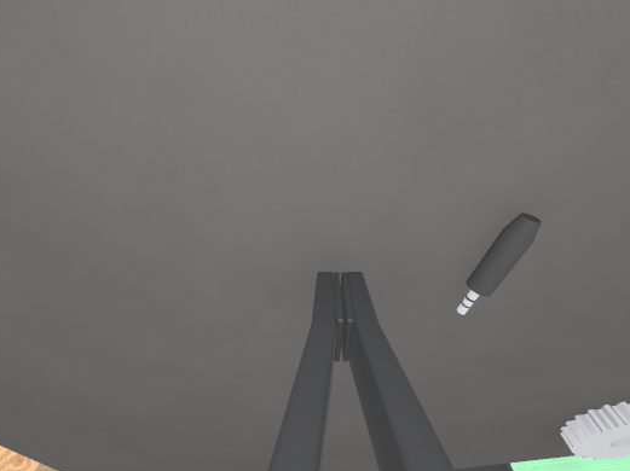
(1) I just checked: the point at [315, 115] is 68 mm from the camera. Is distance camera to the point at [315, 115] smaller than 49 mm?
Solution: No.
